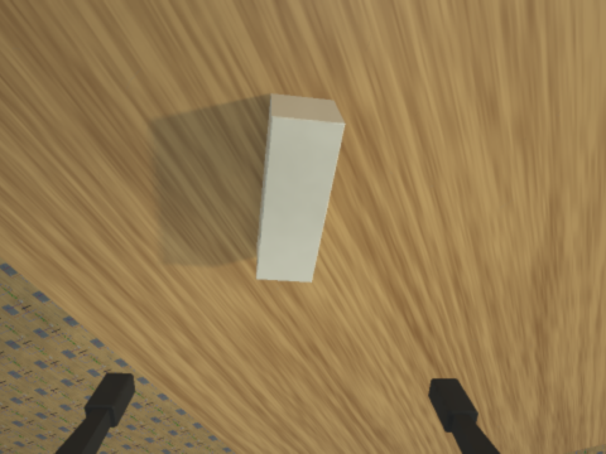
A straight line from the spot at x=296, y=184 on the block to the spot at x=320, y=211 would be 1 in long.
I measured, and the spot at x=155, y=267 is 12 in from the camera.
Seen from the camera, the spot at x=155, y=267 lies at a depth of 12 in.
